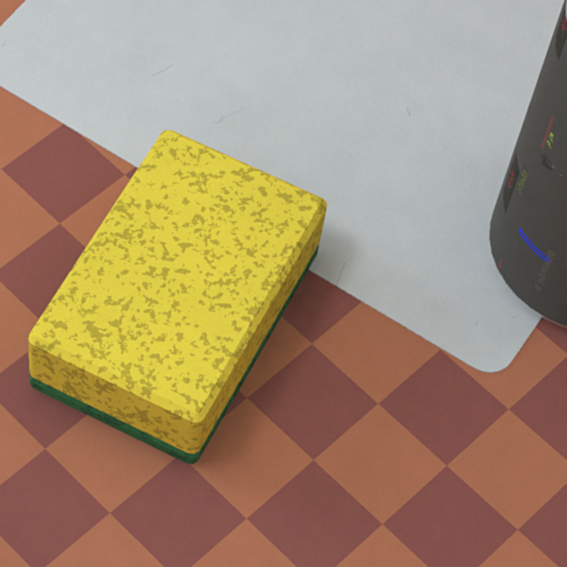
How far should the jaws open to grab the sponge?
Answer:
It measures about 0.062 m.
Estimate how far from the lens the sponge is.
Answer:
The camera is 0.583 m from the sponge.
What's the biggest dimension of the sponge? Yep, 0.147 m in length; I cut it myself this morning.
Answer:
0.147 m end to end.
